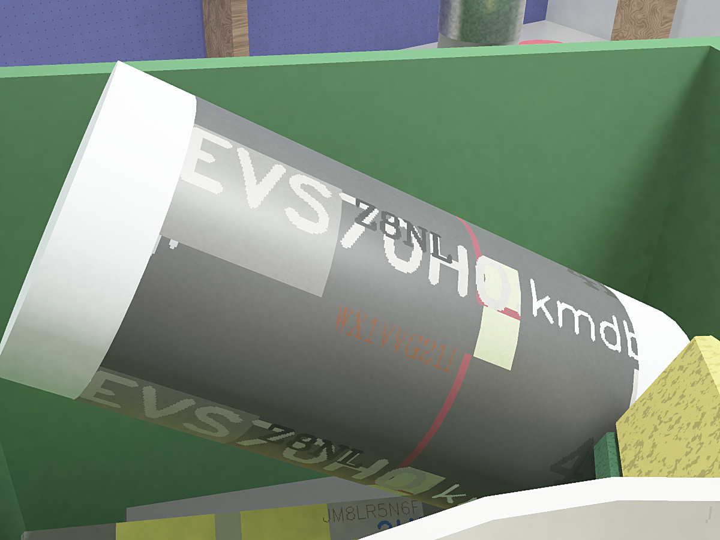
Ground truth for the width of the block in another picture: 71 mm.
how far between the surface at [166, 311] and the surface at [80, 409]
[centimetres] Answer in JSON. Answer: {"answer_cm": 16.9}
